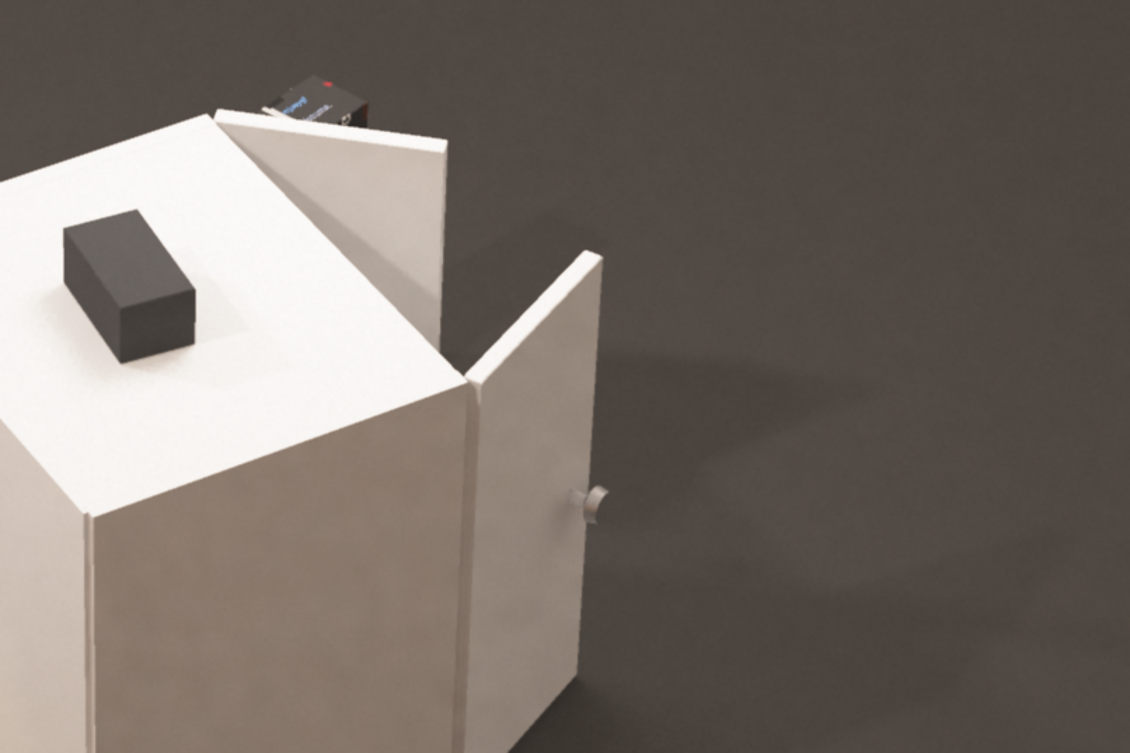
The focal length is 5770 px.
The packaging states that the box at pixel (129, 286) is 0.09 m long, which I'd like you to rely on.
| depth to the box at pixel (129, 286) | 3.14 m. |
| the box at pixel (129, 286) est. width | 0.06 m. |
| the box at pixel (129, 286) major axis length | 0.09 m. |
